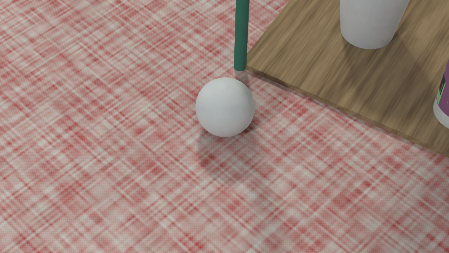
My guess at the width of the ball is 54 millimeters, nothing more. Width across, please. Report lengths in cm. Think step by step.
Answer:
Distance from the camera ≈ 73.6 cm
Endpoints: (195, 107), (254, 107)
Apparent size = 254 - 195 = 59 px
Focal length ≈ 790 px
Actual size = distance from the camera * apparent size / focal length = 73.6 * 59 / 790 = 5.5 cm
